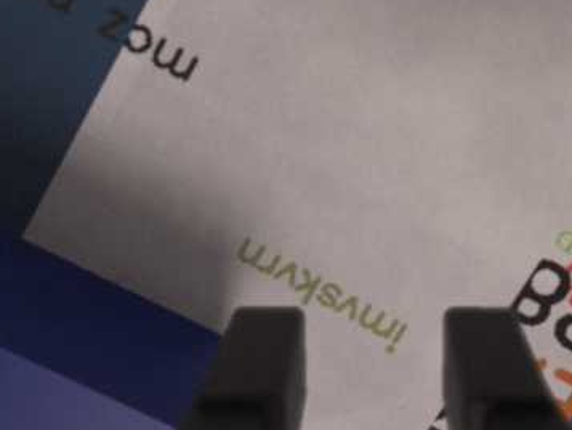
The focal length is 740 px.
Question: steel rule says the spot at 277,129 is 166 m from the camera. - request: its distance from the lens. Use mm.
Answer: About 166mm, going by the photo. Is 166 m a typo?

